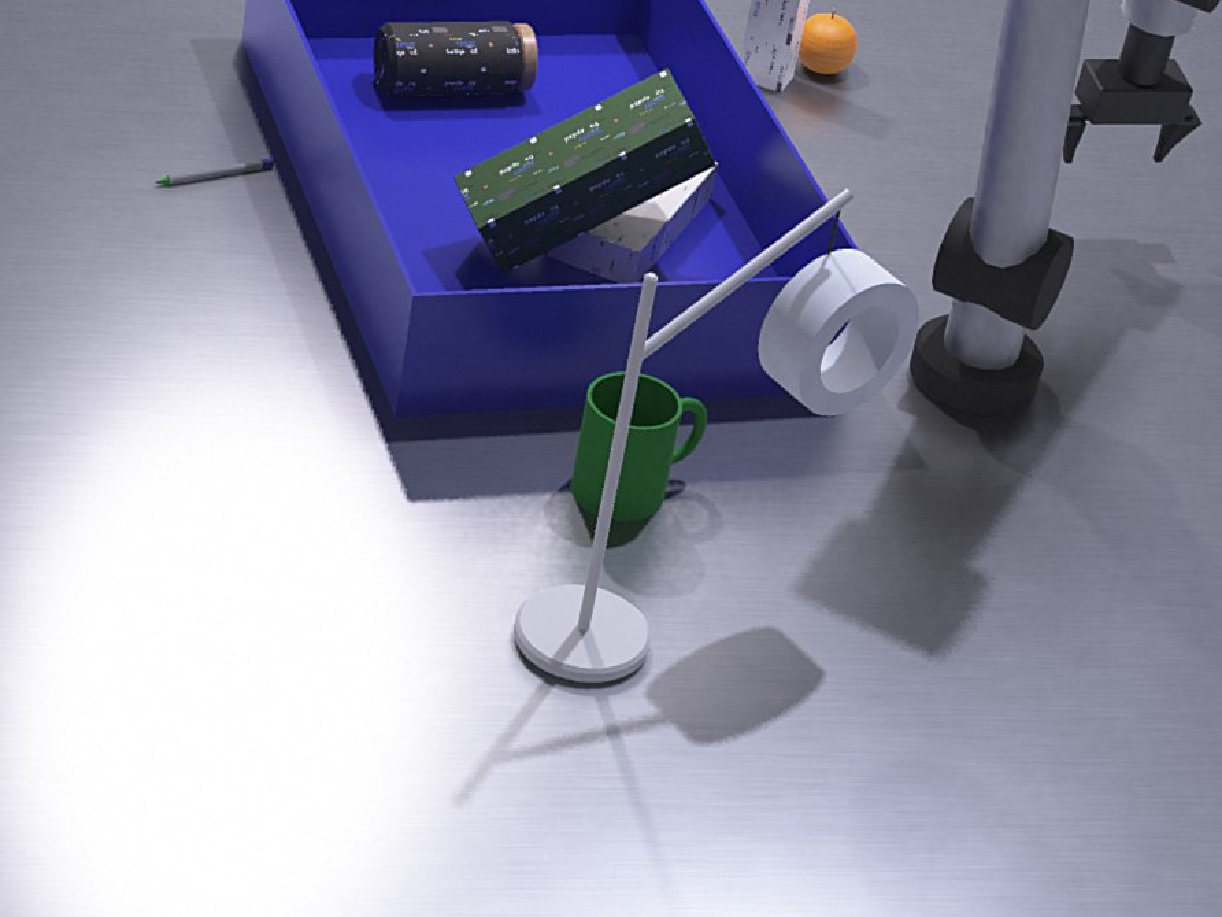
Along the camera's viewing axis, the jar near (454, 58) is 3.09 m out.
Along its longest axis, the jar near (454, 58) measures 0.15 m.
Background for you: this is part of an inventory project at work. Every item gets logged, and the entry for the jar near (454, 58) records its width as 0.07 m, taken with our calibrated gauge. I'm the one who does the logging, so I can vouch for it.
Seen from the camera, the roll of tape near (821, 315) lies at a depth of 2.52 m.
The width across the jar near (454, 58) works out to 0.07 m.
